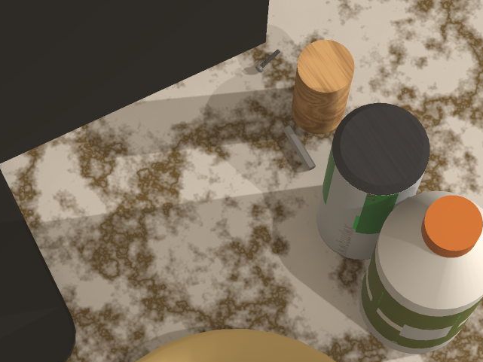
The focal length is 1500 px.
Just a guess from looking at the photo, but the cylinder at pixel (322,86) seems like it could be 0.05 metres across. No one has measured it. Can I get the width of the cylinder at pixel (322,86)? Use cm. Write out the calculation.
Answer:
Distance from the camera ≈ 89.4 cm
Endpoints: (295, 82), (349, 91)
Size in pixels = √((349 − 295)² + (91 − 82)²) = 55 px
True size = distance from the camera × size in pixels / focal length = 89.4 × 55 / 1500 = 3.3 cm
